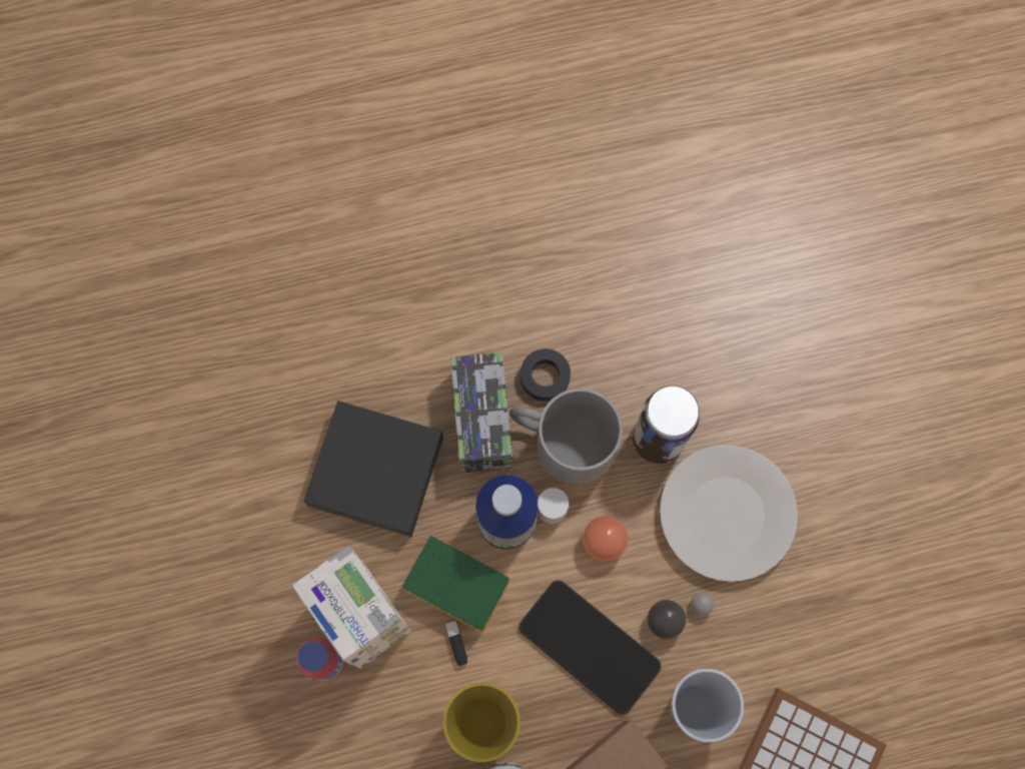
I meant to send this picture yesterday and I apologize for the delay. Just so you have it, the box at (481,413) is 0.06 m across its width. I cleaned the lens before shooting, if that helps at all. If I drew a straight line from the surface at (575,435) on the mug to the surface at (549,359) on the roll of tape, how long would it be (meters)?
A string stretched from the surface at (575,435) on the mug to the surface at (549,359) on the roll of tape would measure 0.1 m.
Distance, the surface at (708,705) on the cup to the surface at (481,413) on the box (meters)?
The 3D distance between the surface at (708,705) on the cup and the surface at (481,413) on the box comes to 0.42 m.
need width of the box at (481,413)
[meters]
For the box at (481,413), the width is 0.06 m.
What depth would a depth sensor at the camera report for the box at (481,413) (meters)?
The distance from the camera to the box at (481,413) is 1.54 m.
